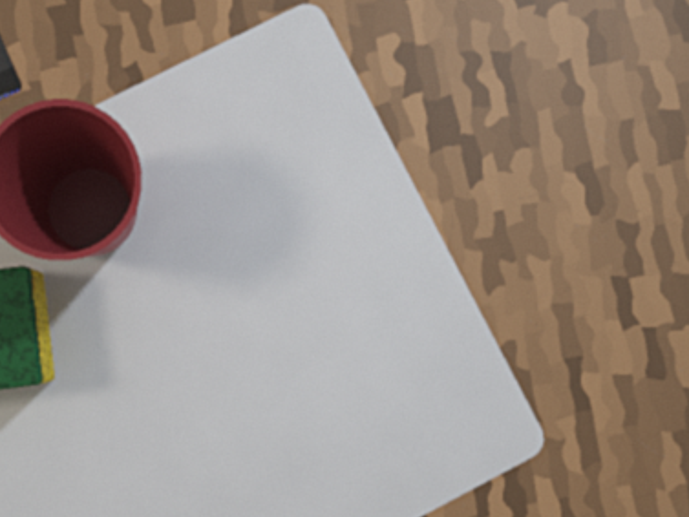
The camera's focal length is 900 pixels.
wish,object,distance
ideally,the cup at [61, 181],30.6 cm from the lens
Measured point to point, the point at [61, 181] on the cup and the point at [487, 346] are 23.9 cm apart.
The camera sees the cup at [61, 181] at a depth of 45.4 cm.
